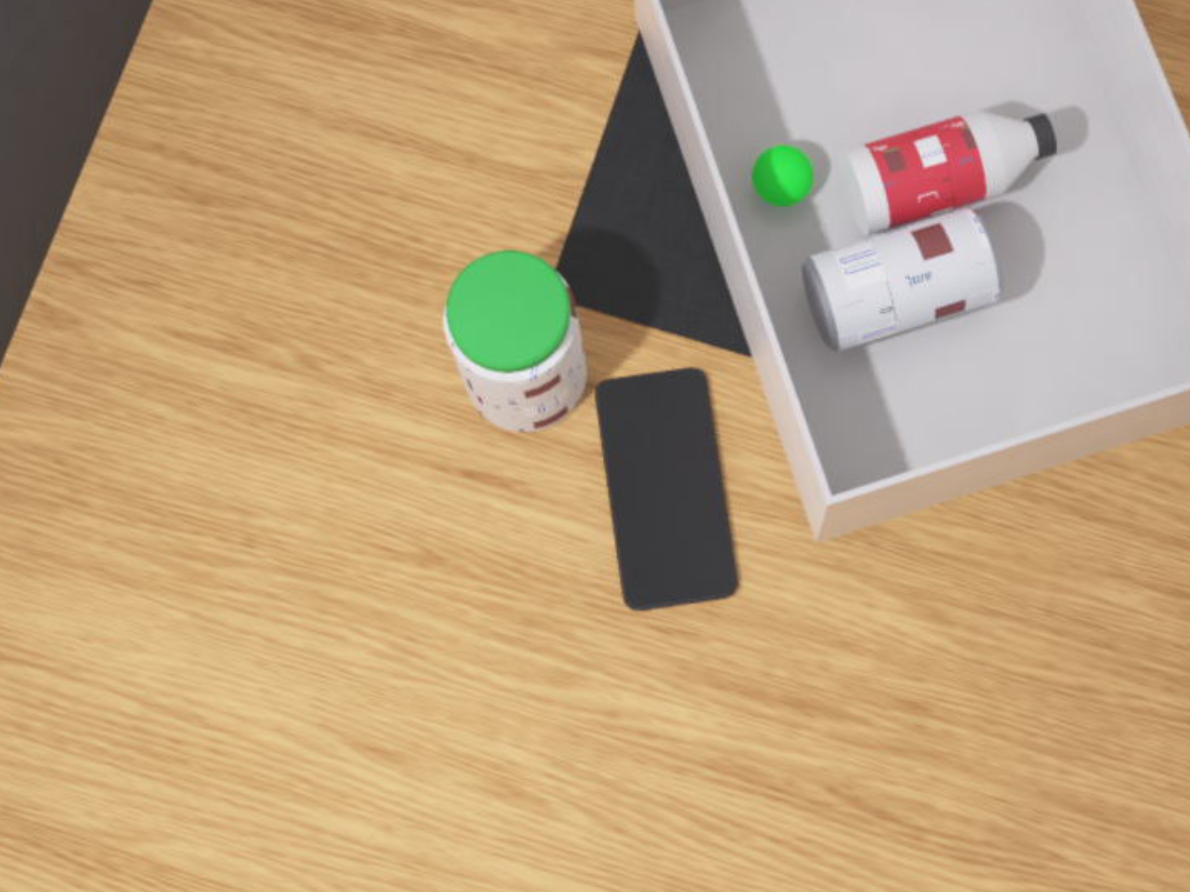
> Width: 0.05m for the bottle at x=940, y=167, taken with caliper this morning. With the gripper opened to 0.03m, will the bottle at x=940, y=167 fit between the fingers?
no
